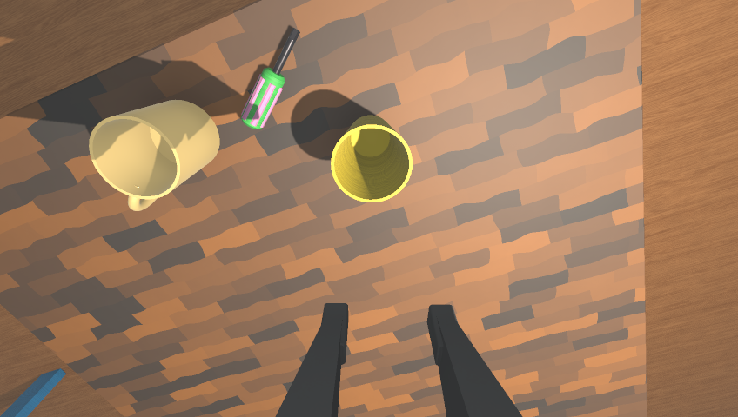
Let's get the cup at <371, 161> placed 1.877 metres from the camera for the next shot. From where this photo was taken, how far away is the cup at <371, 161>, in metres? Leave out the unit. 0.384
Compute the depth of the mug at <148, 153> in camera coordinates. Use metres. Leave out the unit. 0.372
